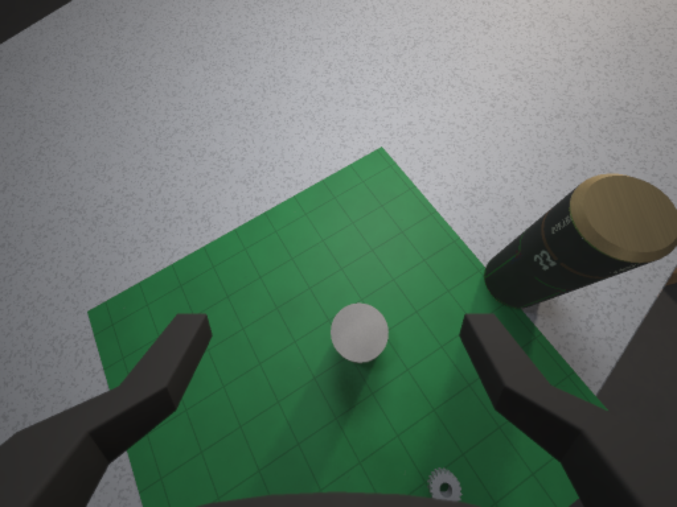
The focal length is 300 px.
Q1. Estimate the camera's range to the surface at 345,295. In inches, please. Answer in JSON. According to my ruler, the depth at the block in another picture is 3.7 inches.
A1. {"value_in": 11.4}

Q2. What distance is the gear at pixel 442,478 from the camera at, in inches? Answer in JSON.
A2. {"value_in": 8.9}

